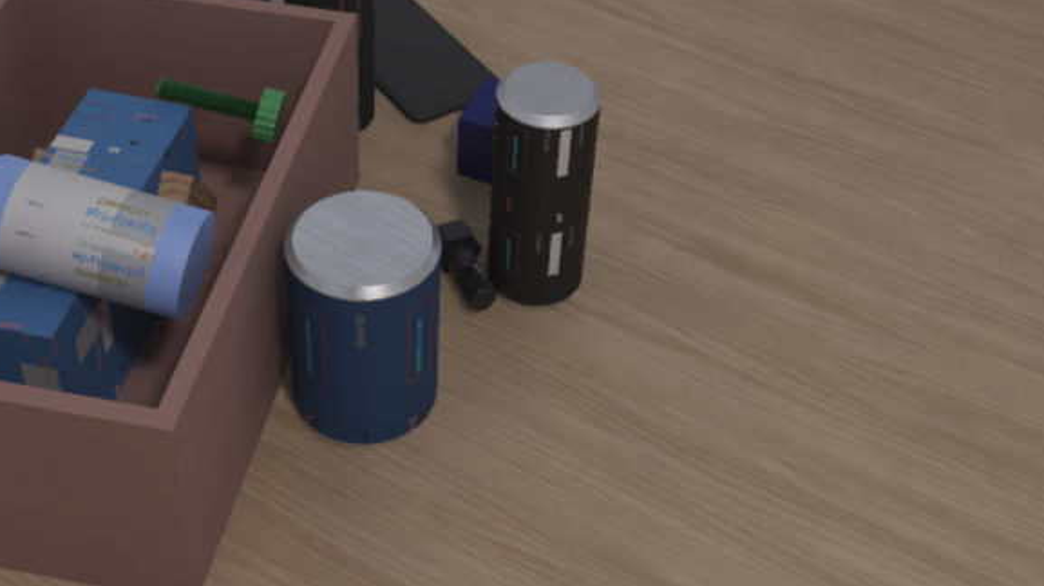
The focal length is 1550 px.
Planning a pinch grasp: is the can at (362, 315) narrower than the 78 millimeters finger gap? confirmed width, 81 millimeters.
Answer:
No
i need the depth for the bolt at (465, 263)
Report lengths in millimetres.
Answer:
968
